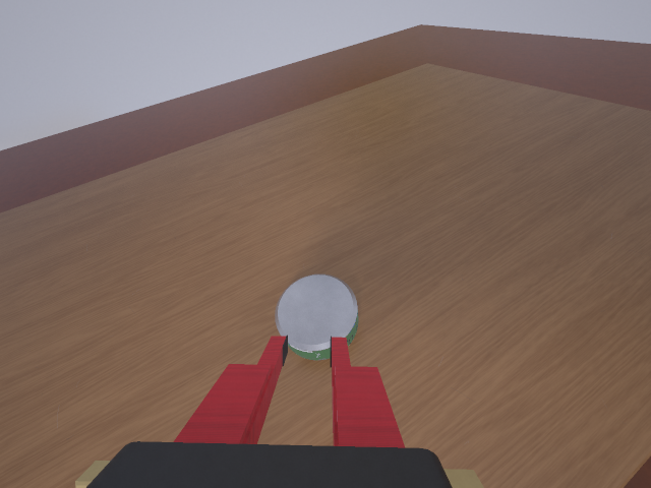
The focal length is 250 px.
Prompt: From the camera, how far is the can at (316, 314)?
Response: roughly 249mm

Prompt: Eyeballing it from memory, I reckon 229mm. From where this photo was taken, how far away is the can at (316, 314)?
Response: roughly 249mm

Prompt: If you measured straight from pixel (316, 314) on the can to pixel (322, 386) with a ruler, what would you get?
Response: roughly 66mm

